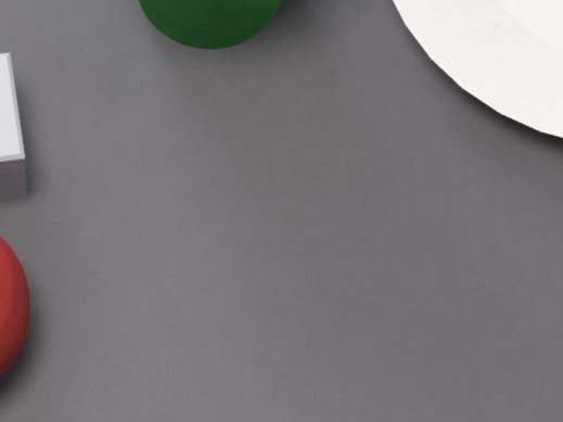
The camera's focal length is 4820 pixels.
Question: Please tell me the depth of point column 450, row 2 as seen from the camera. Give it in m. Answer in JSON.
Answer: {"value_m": 1.7}

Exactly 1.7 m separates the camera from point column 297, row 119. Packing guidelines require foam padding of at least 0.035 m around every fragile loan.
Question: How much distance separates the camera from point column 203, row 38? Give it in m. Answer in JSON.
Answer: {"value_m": 1.7}

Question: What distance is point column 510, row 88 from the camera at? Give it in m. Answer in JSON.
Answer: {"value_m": 1.7}

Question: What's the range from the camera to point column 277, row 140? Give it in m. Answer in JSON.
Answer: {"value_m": 1.7}

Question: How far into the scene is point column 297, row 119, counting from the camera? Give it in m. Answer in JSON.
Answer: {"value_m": 1.7}

